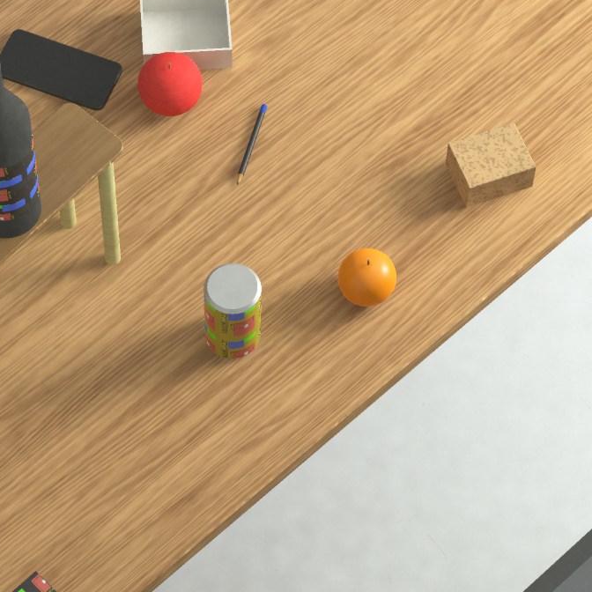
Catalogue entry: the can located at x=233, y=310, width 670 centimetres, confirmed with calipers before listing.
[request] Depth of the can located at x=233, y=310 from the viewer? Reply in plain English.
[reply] 295 centimetres or so.
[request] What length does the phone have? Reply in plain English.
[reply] I'd say 15 centimetres.
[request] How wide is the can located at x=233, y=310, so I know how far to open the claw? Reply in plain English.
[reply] About 6 centimetres, going by the photo. Is 670 centimetres a typo?
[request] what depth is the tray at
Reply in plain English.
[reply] Around 329 centimetres.
